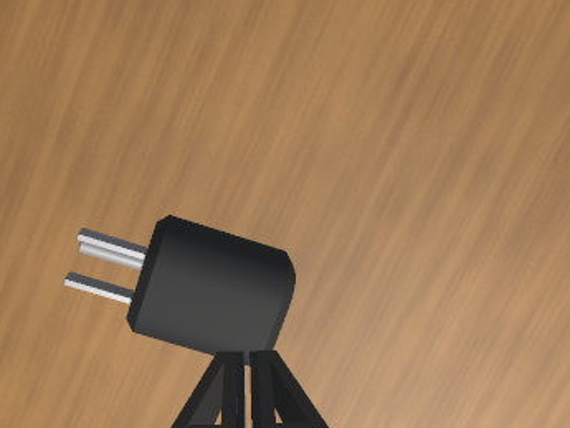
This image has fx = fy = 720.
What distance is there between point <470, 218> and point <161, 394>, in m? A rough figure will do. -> 0.11 meters
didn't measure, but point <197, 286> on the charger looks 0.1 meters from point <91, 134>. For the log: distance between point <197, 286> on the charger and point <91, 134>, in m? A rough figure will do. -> 0.05 meters
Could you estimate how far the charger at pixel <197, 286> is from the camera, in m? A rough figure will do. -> 0.18 meters
